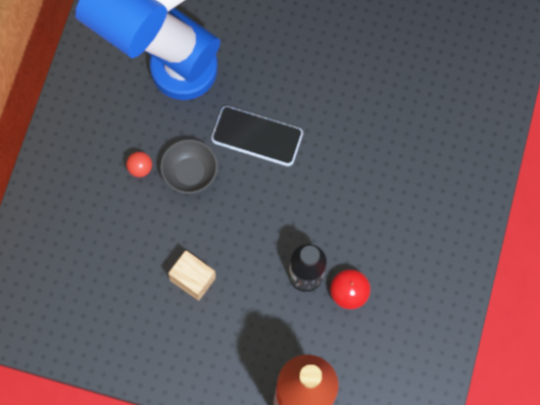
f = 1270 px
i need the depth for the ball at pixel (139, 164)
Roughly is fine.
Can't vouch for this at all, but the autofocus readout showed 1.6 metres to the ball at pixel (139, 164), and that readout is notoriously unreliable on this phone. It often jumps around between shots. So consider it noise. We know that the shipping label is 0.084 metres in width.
Looks like 2.1 metres.

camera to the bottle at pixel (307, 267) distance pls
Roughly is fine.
I'd say 2 metres.

